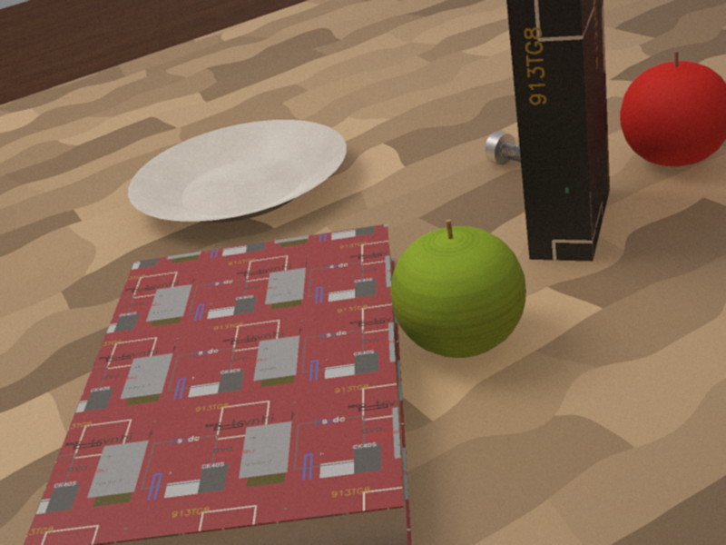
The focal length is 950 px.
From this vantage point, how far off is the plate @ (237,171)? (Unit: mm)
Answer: About 749 mm.
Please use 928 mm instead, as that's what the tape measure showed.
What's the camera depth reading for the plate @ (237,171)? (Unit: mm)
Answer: 928 mm.
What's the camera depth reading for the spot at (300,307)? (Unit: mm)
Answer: The camera is 650 mm from the spot at (300,307).
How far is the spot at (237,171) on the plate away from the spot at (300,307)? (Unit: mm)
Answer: 314 mm
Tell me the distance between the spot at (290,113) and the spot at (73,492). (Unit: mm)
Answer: It comes to 605 mm.
